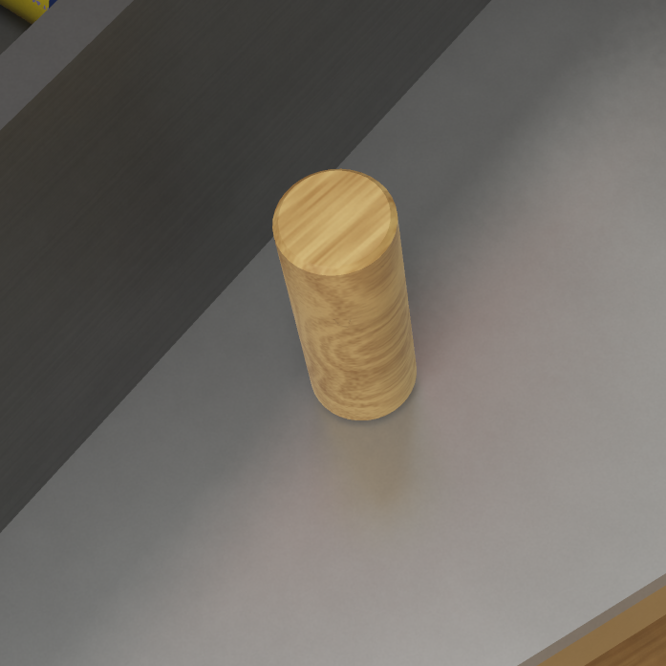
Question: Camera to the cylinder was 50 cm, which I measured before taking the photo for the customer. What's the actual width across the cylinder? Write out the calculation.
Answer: Distance from the camera = 50.0 cm, as given
Edge pixels: (291, 306), (405, 283)
Span in pixels = √((405 − 291)² + (306 − 283)²) = 116 px
Focal length ≈ 1640 px
Real span = distance from the camera × span in pixels ÷ focal length = 50.0 × 116 ÷ 1640 = 3.5 cm
